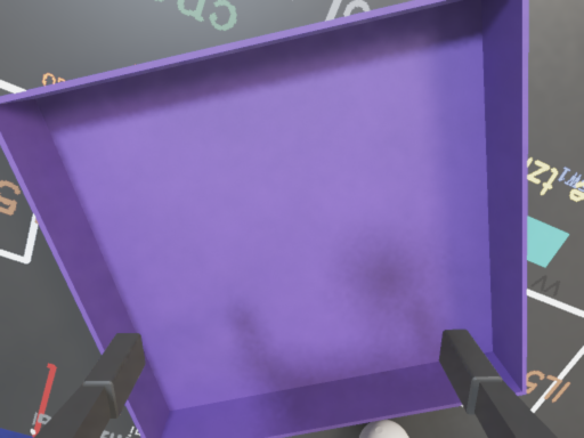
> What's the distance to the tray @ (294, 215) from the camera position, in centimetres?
Approximately 24.3 cm
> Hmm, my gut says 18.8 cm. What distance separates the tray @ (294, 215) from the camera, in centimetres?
Approximately 24.3 cm
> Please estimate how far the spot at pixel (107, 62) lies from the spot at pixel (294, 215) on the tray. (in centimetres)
Approximately 13.1 cm
